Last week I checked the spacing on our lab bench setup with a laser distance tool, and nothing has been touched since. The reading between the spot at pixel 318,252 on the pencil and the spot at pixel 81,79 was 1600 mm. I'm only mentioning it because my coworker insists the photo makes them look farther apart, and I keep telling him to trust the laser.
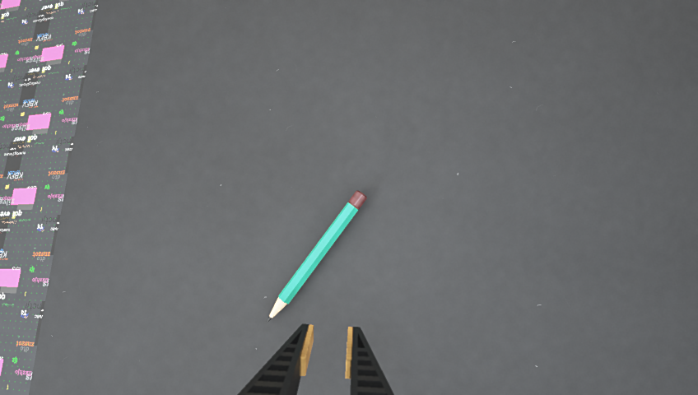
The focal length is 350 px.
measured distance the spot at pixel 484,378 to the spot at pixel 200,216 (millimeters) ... 251
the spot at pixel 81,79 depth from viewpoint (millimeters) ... 1375
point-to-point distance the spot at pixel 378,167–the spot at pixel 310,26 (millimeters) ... 148
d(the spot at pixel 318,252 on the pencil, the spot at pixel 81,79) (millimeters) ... 1600
